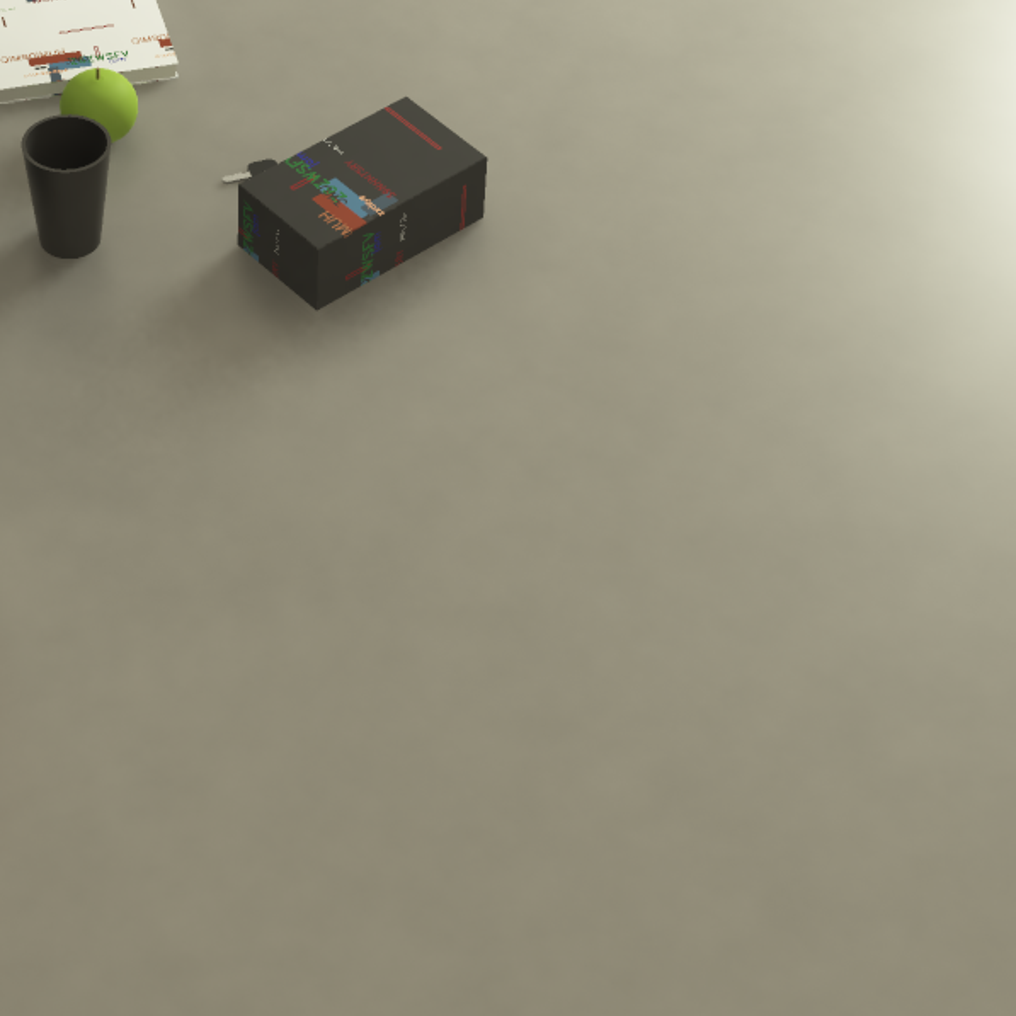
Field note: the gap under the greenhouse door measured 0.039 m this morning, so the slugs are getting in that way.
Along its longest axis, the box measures 0.18 m.
